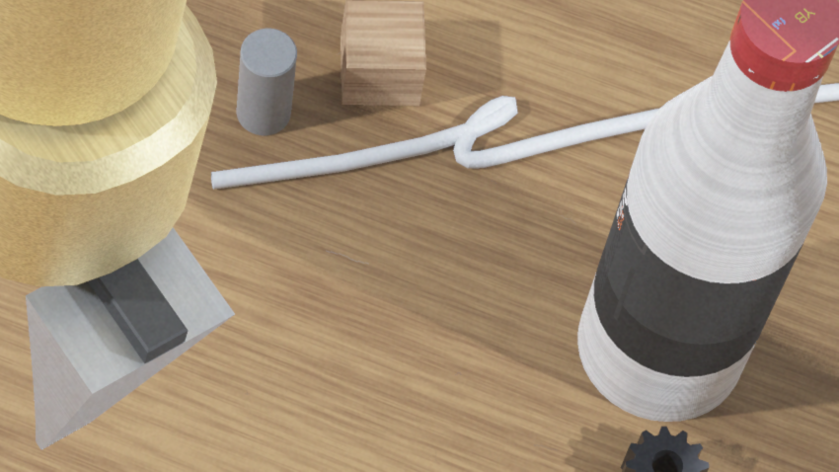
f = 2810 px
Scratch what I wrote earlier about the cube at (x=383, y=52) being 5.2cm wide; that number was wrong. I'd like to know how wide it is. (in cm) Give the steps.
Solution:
Depth ~ 103.9 cm
Edges: (341, 52), (424, 52)
Size in pixels = 424 - 341 = 83 px
Physical size = depth * size in pixels / focal length = 103.9 * 83 / 2810 = 3.1 cm
